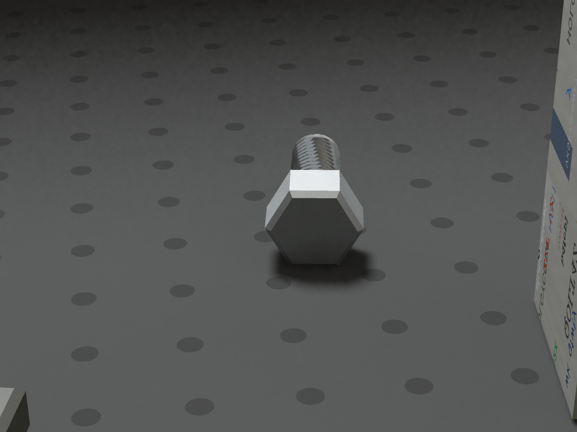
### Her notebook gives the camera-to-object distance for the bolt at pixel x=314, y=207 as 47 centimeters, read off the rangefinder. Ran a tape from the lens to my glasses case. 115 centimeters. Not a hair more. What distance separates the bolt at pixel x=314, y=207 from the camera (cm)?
47 centimeters.

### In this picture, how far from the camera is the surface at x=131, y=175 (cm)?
55 centimeters.

